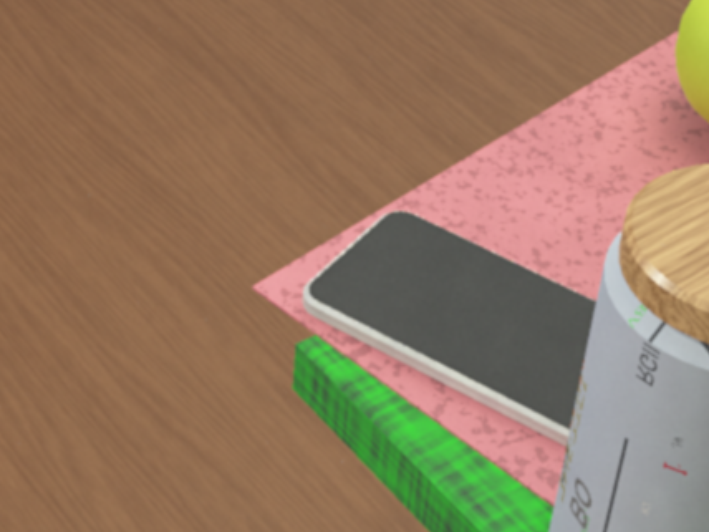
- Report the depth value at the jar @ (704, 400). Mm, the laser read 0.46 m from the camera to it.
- The jar @ (704, 400) has a depth from the camera of 0.46 m.
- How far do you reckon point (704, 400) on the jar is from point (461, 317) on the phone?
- A string stretched from point (704, 400) on the jar to point (461, 317) on the phone would measure 0.165 m.
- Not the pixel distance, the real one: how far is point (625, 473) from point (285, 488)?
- The 3D distance between point (625, 473) and point (285, 488) comes to 0.893 m.
